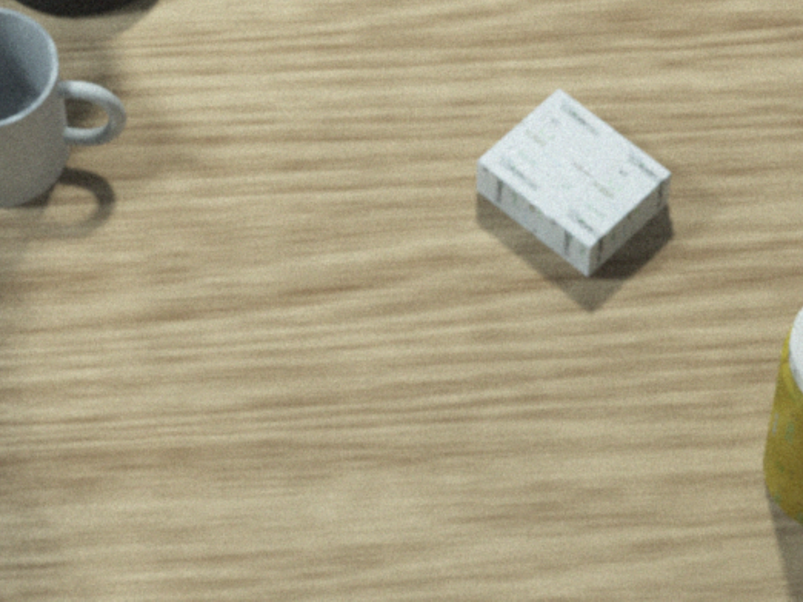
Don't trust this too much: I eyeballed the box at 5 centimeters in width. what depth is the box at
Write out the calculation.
True size ≈ 9.1 cm
Endpoints: (510, 132), (635, 230)
Apparent size = sqrt((635 - 510)^2 + (230 - 132)^2) = 159 px
Focal length ≈ 3430 px
Depth = focal length * true size / apparent size = 3430 * 9.1 / 159 = 196.3 cm
